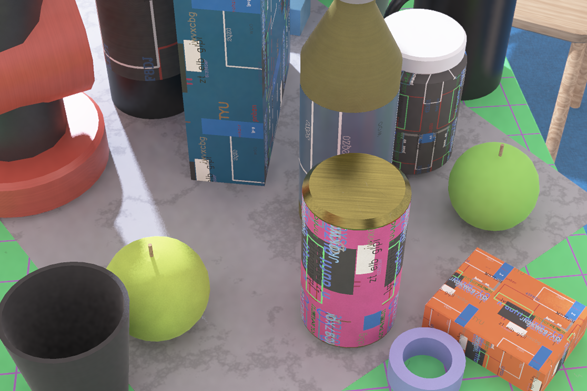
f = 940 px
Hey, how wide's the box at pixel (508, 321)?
9.3 centimetres
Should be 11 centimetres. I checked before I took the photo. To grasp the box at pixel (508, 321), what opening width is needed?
11 centimetres
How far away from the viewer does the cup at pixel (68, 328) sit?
68.7 centimetres
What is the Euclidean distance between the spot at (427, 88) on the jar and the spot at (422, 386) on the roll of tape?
26.3 centimetres
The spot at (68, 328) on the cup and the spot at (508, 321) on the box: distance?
33.1 centimetres
